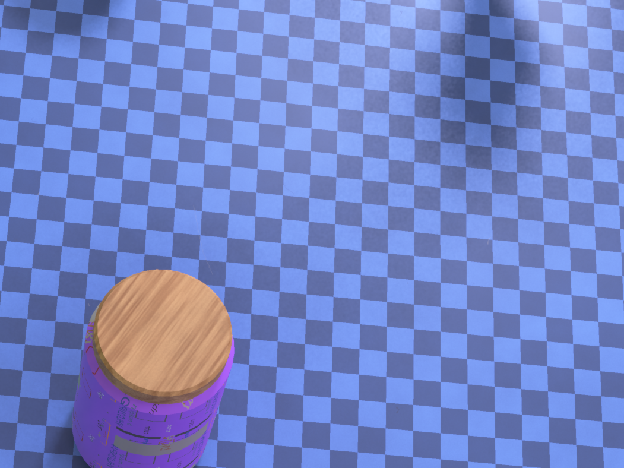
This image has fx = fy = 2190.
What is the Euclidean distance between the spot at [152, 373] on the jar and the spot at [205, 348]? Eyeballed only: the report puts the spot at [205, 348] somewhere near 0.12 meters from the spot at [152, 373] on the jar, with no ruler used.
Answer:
0.03 meters
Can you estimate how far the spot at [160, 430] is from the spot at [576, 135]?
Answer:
0.41 meters
